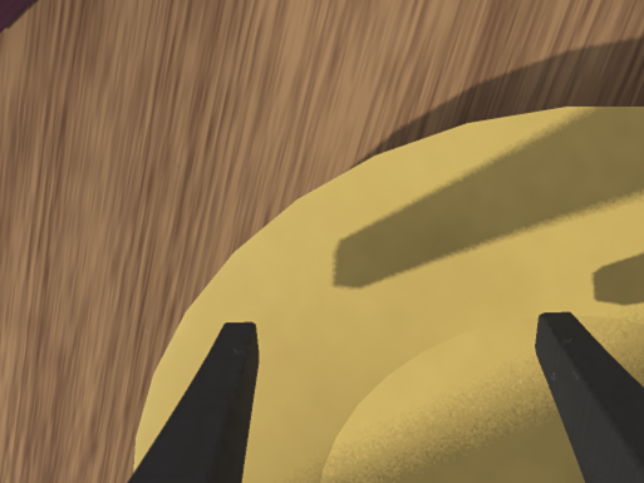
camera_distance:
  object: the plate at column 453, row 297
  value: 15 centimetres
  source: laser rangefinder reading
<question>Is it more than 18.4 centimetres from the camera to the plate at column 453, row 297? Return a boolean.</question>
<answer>false</answer>
